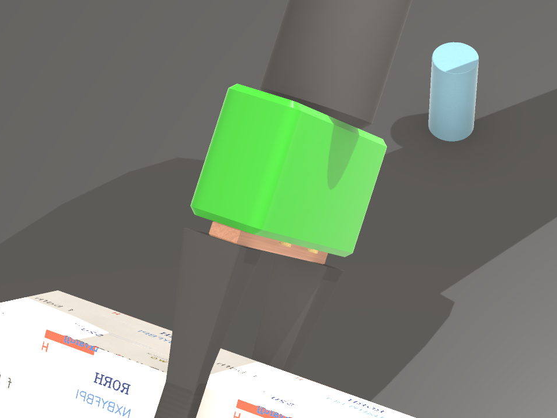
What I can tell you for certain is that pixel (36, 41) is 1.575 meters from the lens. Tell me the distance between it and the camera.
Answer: 1.575 meters
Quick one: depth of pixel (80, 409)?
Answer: 1.091 meters
